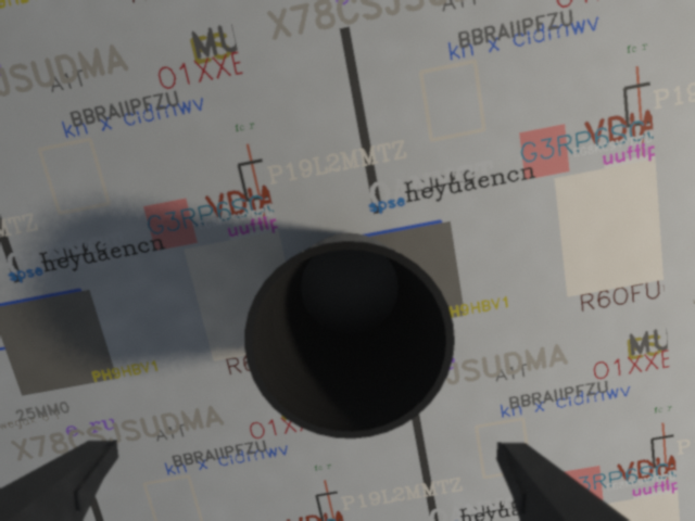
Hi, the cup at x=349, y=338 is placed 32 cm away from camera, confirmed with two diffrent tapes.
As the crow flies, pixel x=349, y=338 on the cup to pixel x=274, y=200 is 8.9 cm.
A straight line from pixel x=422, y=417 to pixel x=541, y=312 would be 9.5 cm long.
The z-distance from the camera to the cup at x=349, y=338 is 32 cm.
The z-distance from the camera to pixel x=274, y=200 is 31.2 cm.
